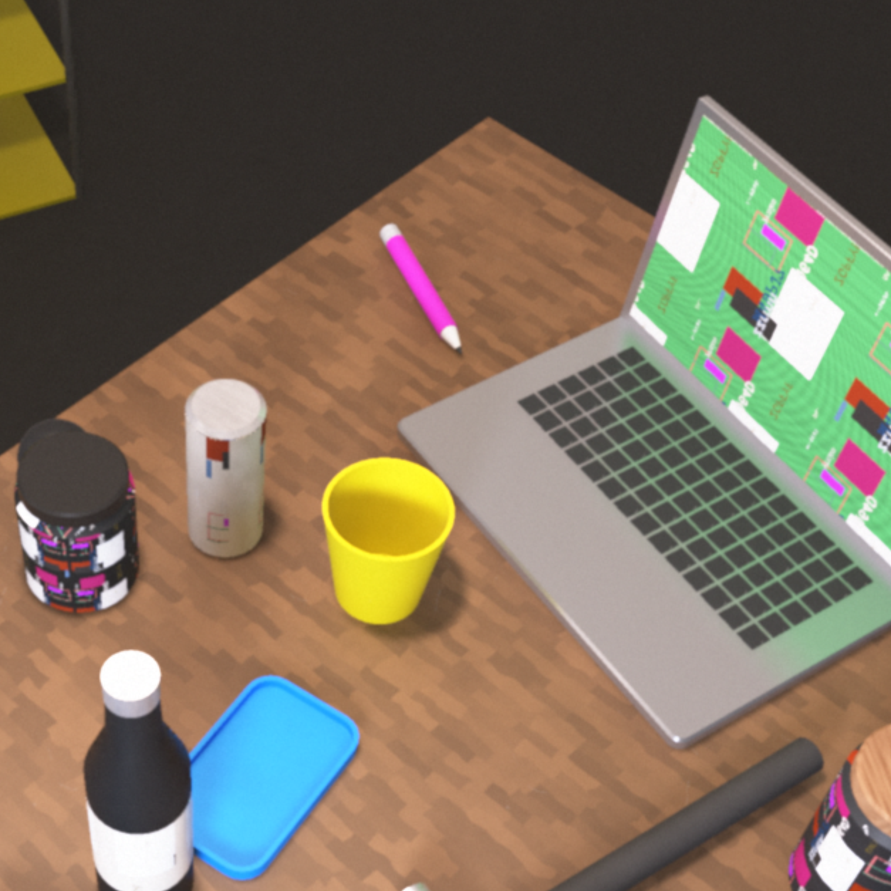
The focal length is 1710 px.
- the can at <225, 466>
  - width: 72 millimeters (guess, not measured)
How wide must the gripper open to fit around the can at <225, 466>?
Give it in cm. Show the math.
Distance from the camera ≈ 113.7 cm
Endpoints: (186, 468), (263, 468)
Size in the image = 263 - 186 = 77 px
Actual size = distance from the camera × size in the image / focal length = 113.7 × 77 / 1710 = 5.1 cm
